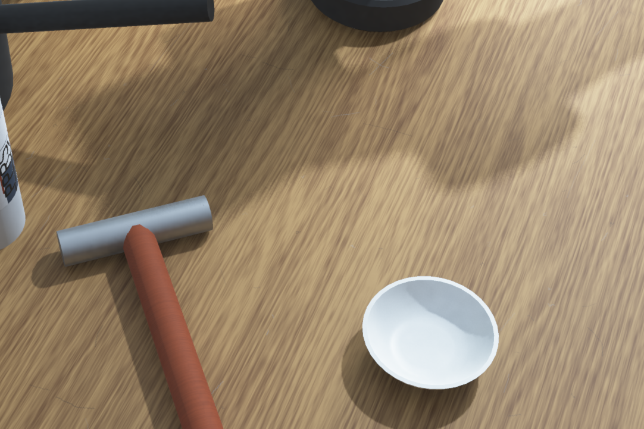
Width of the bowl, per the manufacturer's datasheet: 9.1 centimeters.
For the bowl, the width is 9.1 centimeters.
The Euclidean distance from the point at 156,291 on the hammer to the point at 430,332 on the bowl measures 19.2 centimeters.
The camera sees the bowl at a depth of 83.6 centimeters.
